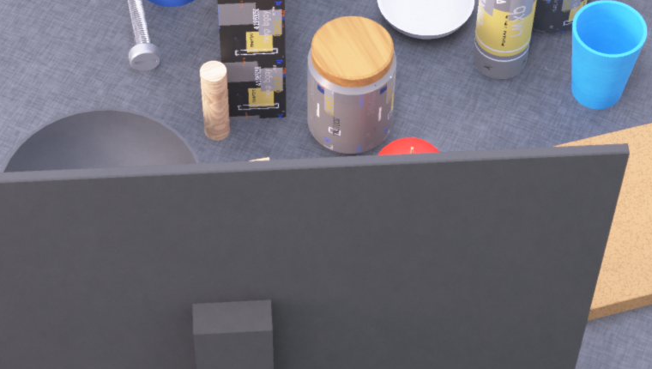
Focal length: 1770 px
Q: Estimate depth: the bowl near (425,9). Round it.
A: The depth is 177 cm.
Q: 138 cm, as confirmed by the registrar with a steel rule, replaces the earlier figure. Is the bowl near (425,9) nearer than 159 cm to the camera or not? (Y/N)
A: Y
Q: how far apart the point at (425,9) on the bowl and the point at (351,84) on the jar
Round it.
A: I get 17 cm.
